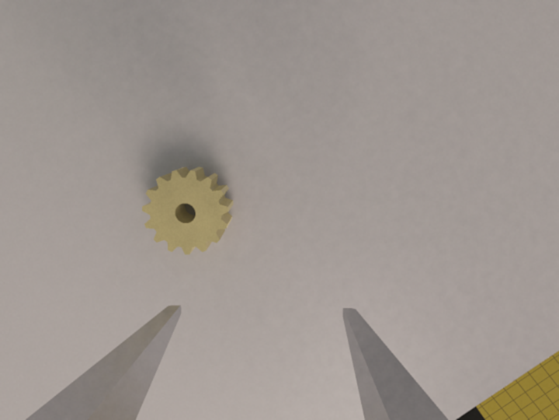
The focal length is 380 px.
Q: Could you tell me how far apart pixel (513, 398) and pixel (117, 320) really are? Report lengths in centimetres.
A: 119
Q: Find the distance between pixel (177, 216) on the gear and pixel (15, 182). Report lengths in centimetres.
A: 10.6
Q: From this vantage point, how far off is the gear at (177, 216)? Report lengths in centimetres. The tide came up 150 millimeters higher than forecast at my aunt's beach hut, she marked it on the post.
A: 21.8
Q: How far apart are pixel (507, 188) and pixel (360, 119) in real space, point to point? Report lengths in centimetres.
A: 9.9
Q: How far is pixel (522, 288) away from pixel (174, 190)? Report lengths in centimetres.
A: 22.4
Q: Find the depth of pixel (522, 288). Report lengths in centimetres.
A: 24.5
